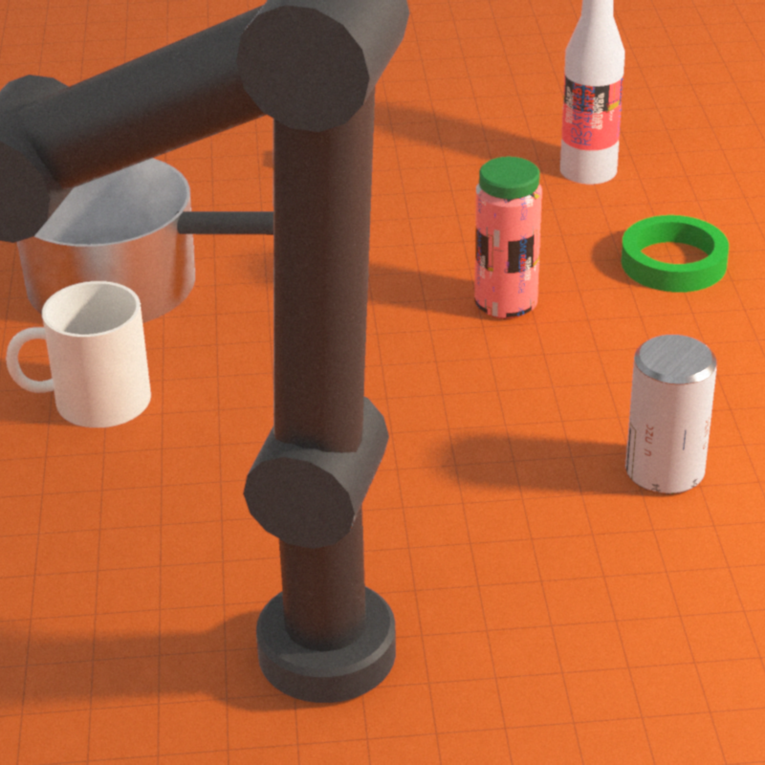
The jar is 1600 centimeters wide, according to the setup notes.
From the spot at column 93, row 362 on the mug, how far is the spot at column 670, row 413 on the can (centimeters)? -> 49 centimeters
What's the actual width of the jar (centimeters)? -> That 1600 centimeters doesn't fit this picture. I'd estimate 6 centimeters.
